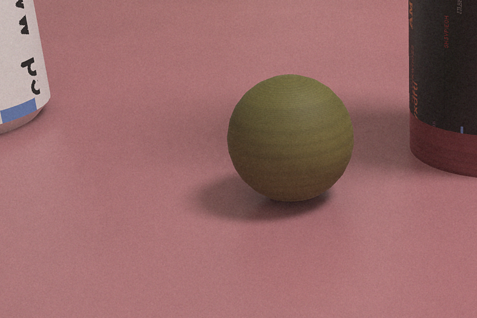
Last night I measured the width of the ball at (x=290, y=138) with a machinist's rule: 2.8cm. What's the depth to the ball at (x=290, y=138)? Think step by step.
Real size = 2.8 cm (as stated)
Edge pixels: (245, 182), (334, 93)
Apparent size = √((334 - 245)² + (182 - 93)²) = 126 px
Focal length ≈ 870 px
Distance from the camera = focal length · real size / apparent size = 870 · 2.8 / 126 = 19.3 cm
